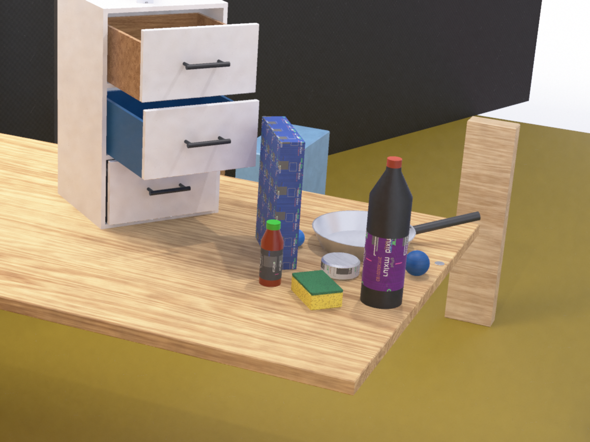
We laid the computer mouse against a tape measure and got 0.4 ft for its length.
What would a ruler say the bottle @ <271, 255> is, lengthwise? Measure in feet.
0.5 ft

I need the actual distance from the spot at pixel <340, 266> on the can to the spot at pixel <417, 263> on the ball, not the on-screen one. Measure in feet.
0.6 ft

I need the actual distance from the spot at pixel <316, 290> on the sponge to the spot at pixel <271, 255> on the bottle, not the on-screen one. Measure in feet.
0.4 ft

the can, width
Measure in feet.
0.3 ft

